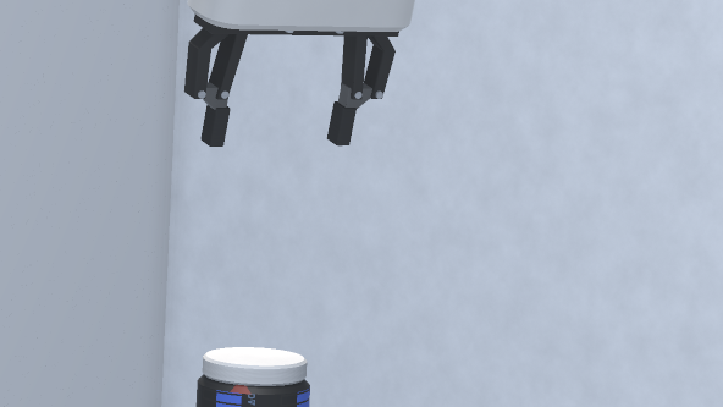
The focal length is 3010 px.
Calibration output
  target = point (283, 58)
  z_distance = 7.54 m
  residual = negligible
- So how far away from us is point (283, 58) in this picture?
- 7.54 m
